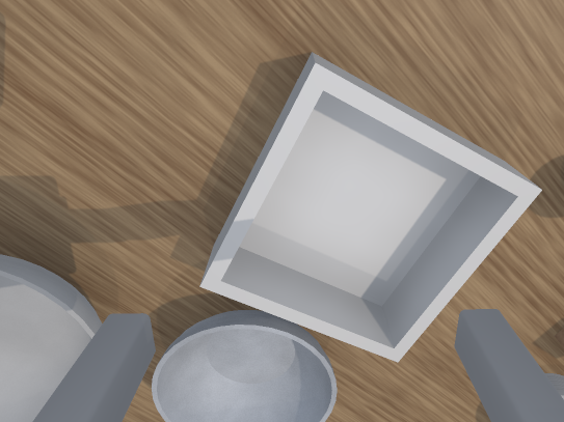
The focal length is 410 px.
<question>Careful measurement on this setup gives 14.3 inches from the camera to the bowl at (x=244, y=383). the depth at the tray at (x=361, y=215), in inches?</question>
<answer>roughly 11.3 inches</answer>
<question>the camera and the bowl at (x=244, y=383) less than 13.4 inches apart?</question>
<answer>no</answer>
